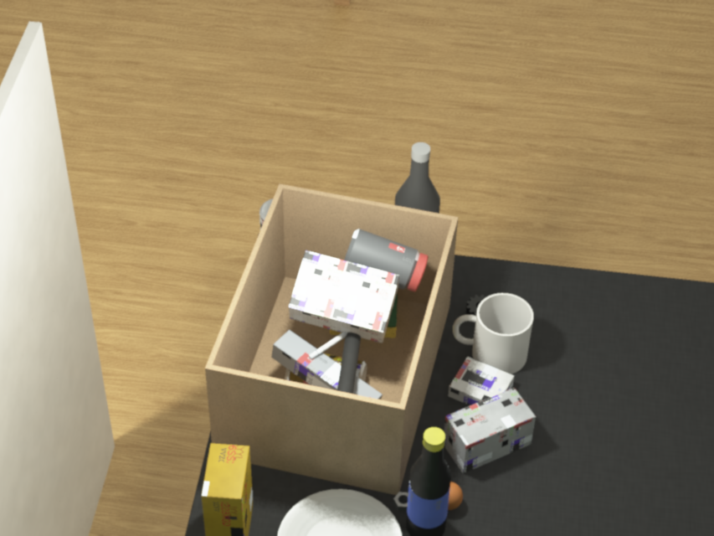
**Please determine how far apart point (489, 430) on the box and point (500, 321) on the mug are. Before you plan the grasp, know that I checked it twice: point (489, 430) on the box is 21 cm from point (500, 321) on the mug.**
I get 21 cm.

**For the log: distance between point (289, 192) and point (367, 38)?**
It comes to 150 cm.

